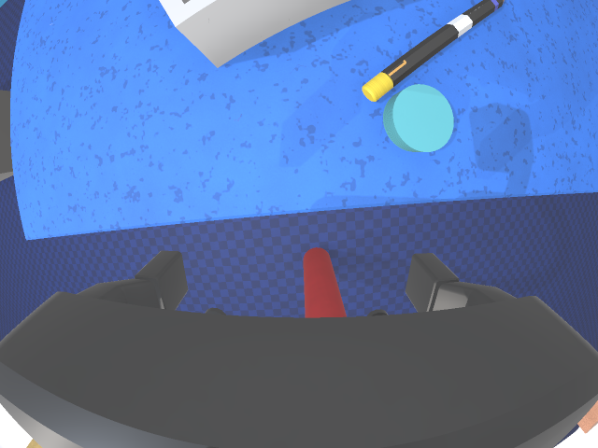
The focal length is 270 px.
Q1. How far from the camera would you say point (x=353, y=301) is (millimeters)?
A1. 932

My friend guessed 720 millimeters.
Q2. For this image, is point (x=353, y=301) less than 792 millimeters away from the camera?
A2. No.

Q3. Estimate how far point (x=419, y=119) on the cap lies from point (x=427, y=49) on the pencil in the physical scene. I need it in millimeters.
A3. 41

